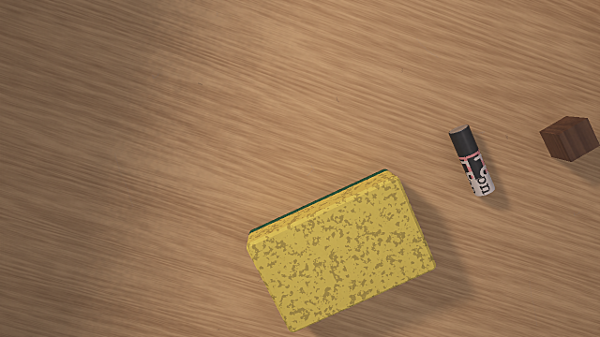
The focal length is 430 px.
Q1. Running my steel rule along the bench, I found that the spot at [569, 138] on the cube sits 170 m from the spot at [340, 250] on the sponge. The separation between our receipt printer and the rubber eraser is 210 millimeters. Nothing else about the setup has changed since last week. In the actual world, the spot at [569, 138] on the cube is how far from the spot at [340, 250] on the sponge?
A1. I think there's been a mix-up: it looks like 170 millimeters, not 170 m.

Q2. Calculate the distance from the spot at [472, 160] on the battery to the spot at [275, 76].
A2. About 146 millimeters.

